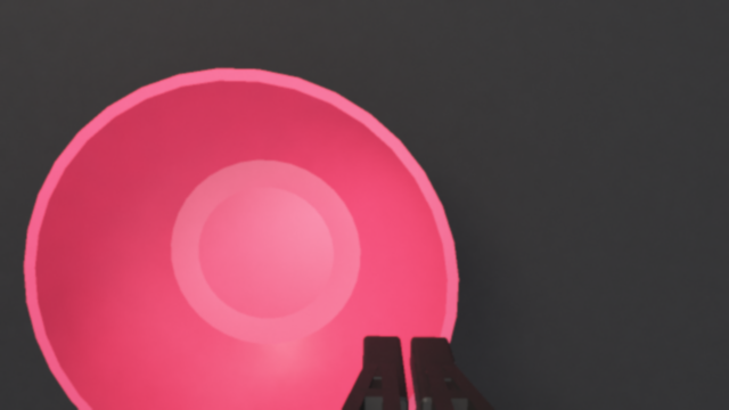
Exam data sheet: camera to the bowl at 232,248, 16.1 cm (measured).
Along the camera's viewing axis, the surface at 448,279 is 12.9 cm out.
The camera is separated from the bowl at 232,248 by 16.1 cm.
